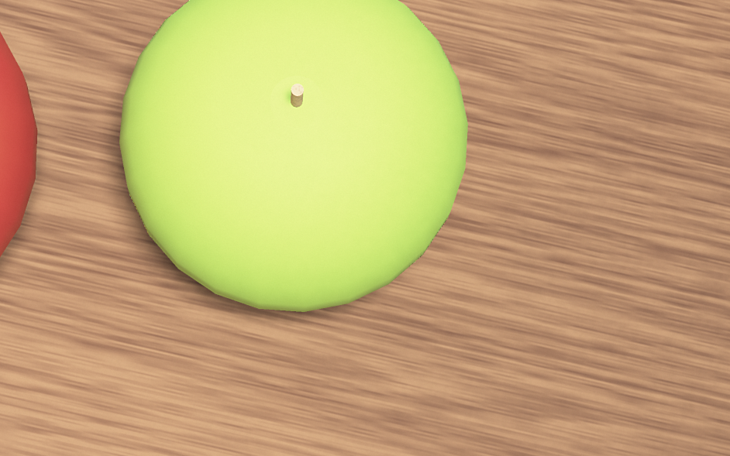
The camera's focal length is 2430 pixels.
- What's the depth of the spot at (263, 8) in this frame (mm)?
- ~499 millimeters.
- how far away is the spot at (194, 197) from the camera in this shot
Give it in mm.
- ~496 millimeters.
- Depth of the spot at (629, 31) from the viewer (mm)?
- ~567 millimeters.
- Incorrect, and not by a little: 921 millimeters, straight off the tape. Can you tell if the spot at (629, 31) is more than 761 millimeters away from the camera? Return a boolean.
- True
